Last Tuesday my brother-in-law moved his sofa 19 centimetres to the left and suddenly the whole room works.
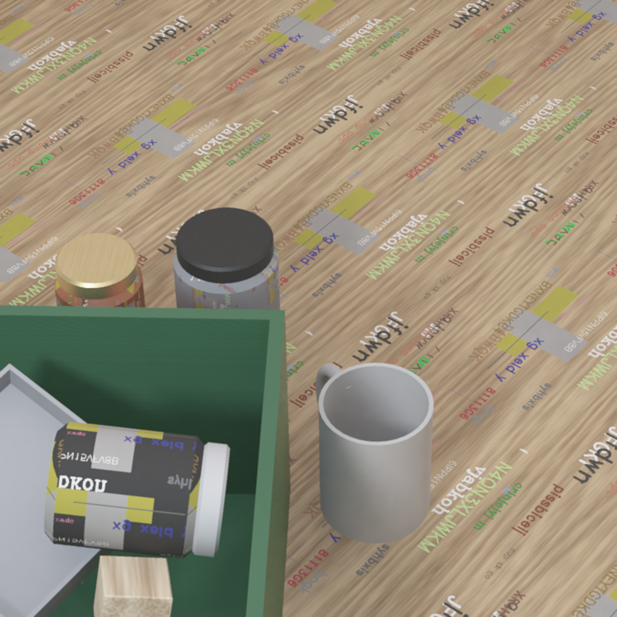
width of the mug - 7.5 centimetres
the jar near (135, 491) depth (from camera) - 112.7 centimetres
